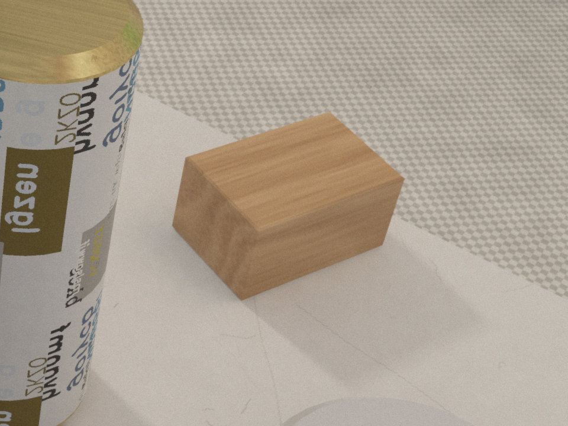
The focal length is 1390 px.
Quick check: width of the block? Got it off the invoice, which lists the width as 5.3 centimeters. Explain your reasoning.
True span: about 5.3 cm (from the question)
Answer: 5.3 cm
